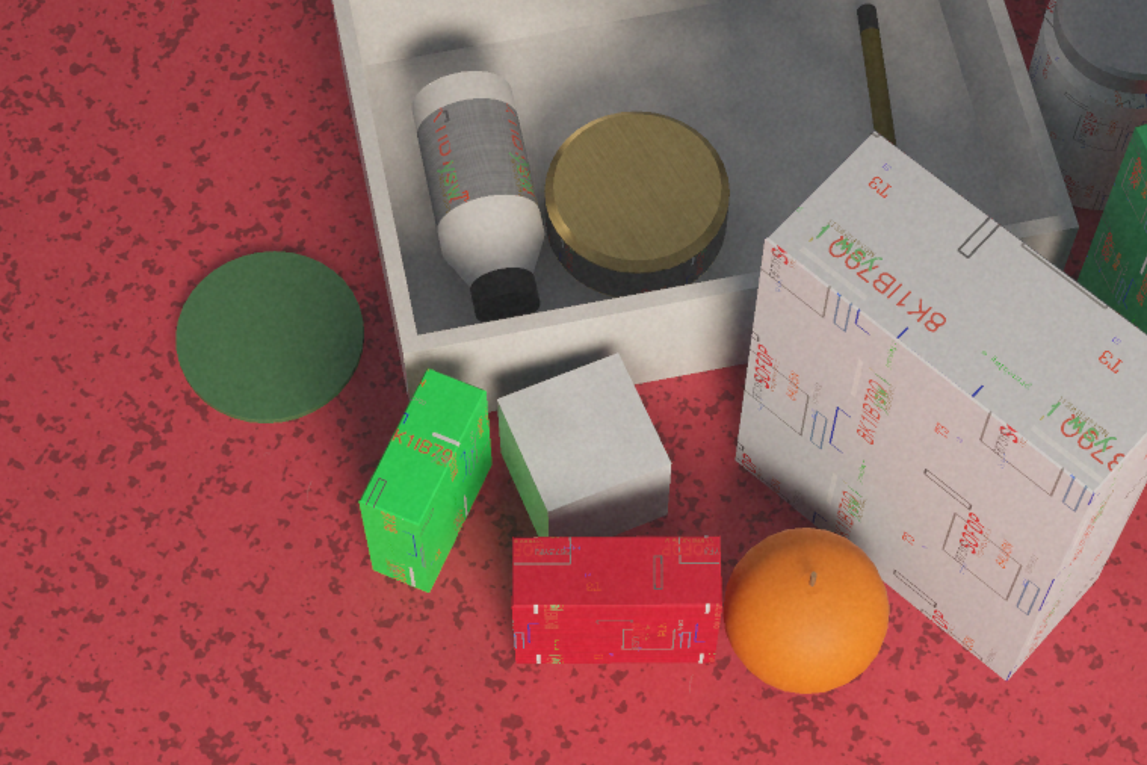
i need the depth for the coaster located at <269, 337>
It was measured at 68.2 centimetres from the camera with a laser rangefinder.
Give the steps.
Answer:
Distance ≈ 68.2 cm (given)
There's nothing to calculate: the depth is 68.2 cm.
